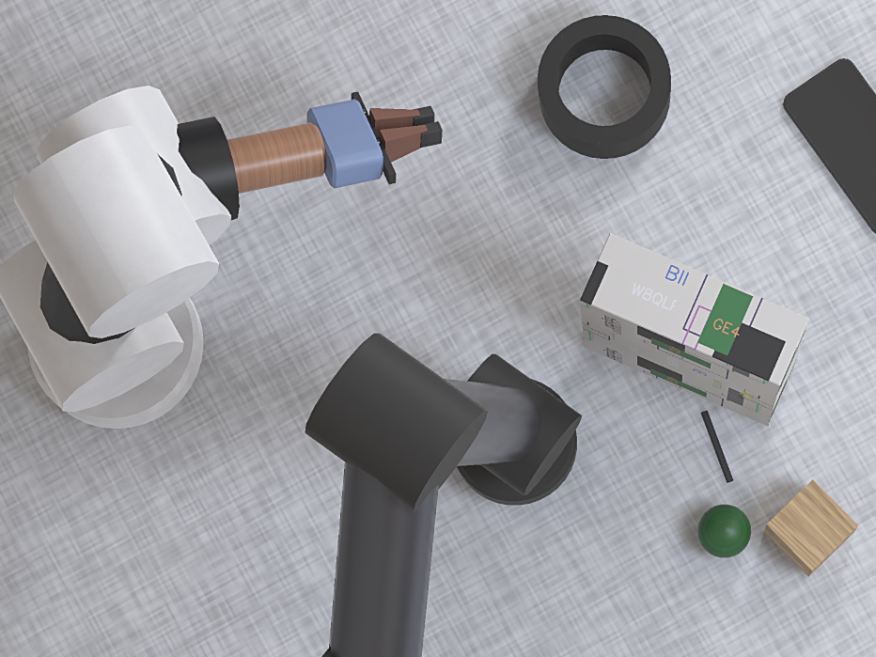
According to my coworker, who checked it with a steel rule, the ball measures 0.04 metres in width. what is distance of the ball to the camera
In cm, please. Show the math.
Actual span = 4.0 cm (from the question)
Edge pixels: (697, 531), (750, 531)
Span in the image = 750 - 697 = 53 px
Focal length ~ 3110 px
Depth = focal length * actual span / span in the image = 3110 * 4.0 / 53 = 234.7 cm
